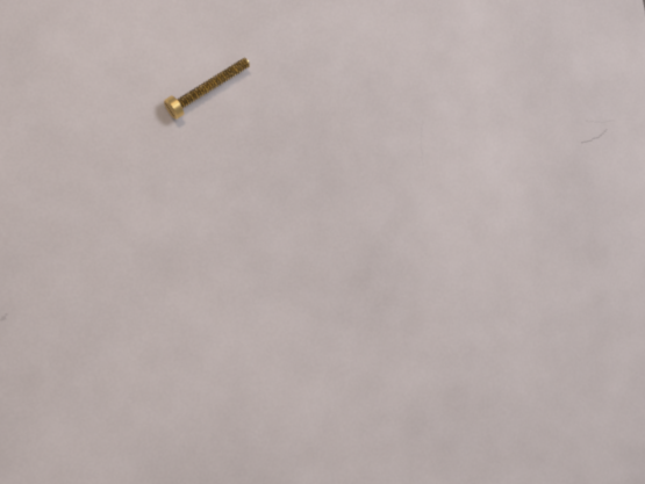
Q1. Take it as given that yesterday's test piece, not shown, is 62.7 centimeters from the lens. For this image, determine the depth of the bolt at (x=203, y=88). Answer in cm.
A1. around 27.6 centimeters

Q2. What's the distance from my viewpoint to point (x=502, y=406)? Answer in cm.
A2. around 31.9 centimeters

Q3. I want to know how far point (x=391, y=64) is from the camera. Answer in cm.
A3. around 30.7 centimeters

